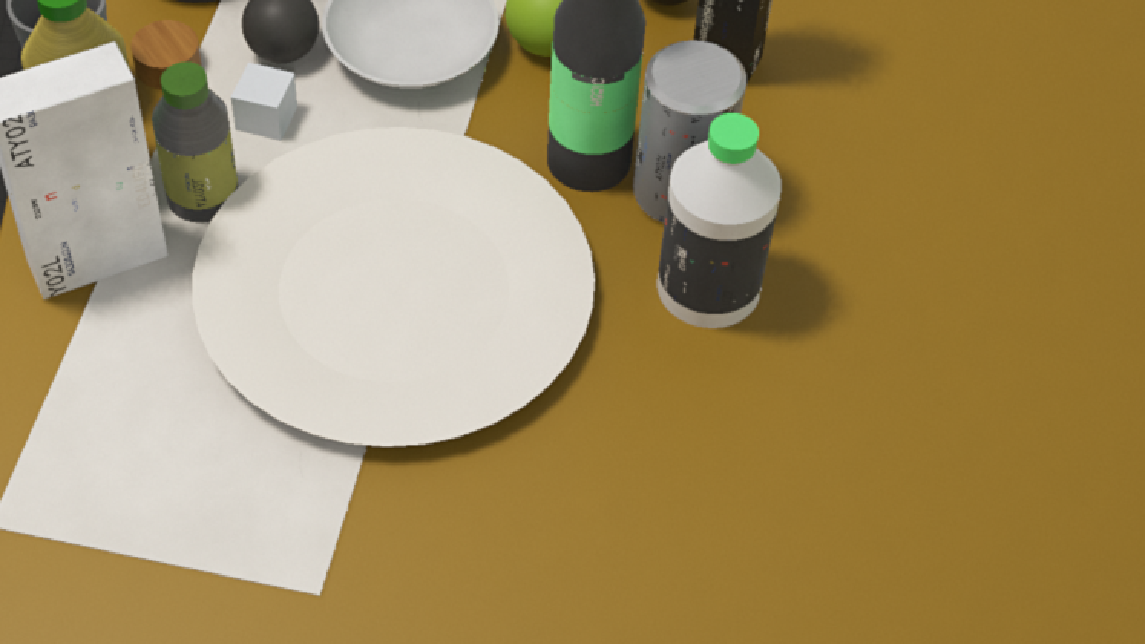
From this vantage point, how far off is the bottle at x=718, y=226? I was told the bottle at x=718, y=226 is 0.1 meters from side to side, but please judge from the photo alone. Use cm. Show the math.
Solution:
Actual span ≈ 6.6 cm
Opposite edges: (667, 210), (771, 230)
Span in pixels = √((771 − 667)² + (230 − 210)²) = 106 px
Focal length ≈ 1960 px
Depth = focal length × actual span ÷ span in pixels = 1960 × 6.6 ÷ 106 = 122.0 cm
